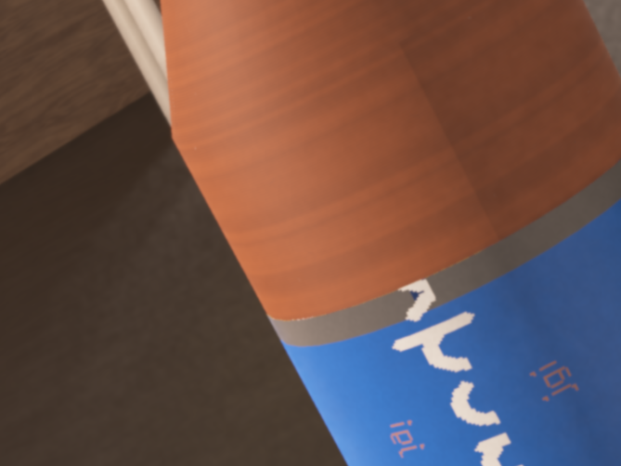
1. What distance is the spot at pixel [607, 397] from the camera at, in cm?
29.5 centimetres
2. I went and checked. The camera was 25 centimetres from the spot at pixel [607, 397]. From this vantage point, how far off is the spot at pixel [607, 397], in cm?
25 centimetres
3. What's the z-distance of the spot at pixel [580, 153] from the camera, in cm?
25 centimetres
